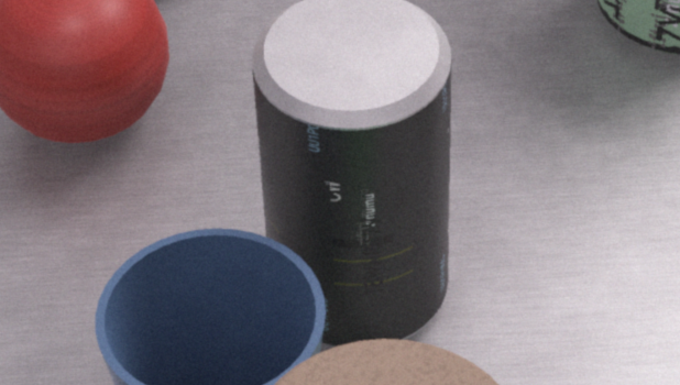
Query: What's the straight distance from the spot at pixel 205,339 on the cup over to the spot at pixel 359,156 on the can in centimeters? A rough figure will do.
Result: 9
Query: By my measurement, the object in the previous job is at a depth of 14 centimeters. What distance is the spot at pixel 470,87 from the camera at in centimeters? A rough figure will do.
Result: 85
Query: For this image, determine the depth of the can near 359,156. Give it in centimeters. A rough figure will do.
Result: 68
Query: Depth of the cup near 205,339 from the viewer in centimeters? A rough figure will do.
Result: 71
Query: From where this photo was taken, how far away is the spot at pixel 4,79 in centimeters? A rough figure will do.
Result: 80
